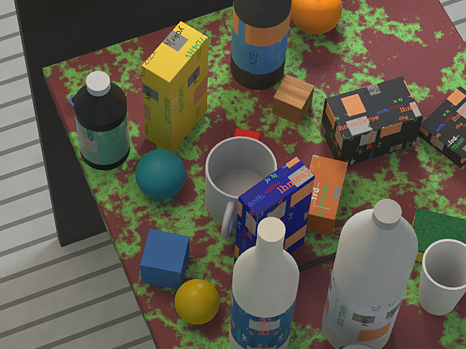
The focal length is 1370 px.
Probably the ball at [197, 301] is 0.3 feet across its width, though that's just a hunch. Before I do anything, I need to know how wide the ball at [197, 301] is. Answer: 0.2 feet.
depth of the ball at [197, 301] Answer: 5.5 feet.
